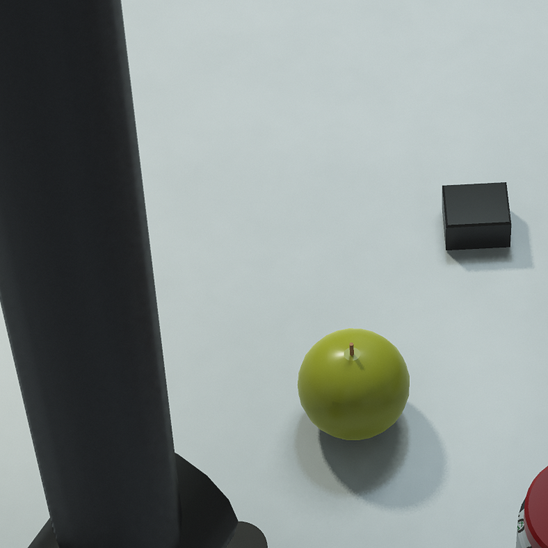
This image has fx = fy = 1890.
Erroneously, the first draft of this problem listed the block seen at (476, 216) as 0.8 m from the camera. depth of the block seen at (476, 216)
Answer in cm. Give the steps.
True size ≈ 4.4 cm
Opposite edges: (443, 217), (510, 214)
Apparent size = √((510 - 443)² + (217 - 214)²) = 67 px
Distance from the camera = focal length · true size / apparent size = 1890 · 4.4 / 67 = 124.1 cm
